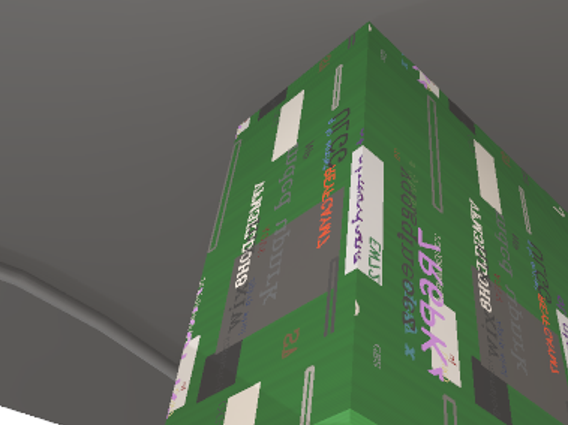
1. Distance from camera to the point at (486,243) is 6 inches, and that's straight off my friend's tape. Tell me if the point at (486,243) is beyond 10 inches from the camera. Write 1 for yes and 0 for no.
0
